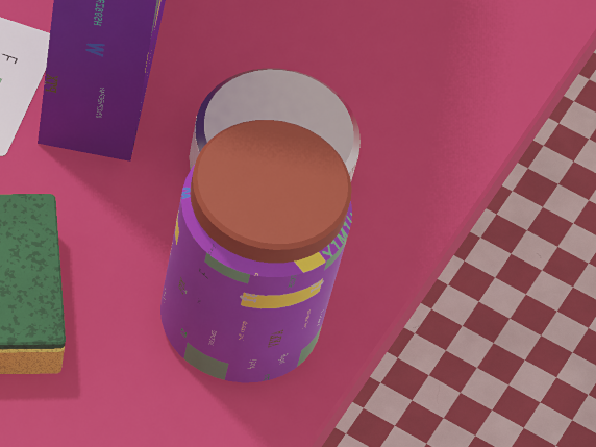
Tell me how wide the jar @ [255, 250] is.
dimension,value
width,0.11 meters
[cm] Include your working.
Actual size = 11.0 cm (given)
No estimate is needed, so the answer is 11.0 cm.
